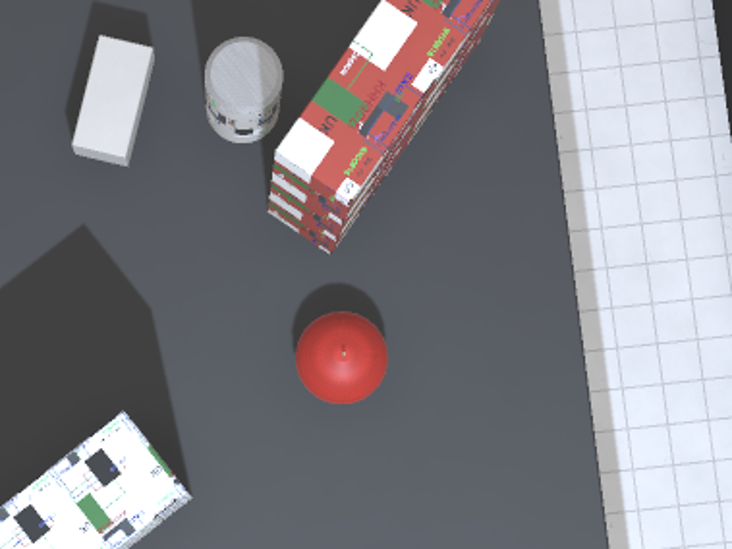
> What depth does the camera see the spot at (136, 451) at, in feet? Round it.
Along the camera's viewing axis, the spot at (136, 451) is 5 ft out.
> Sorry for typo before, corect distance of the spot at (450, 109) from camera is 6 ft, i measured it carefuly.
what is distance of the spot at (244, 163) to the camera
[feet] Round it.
The range from the camera to the spot at (244, 163) is 6 ft.
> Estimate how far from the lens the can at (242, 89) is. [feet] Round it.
The can at (242, 89) sits 6 ft from the camera.
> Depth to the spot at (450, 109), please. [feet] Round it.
The depth of the spot at (450, 109) is 6 ft.
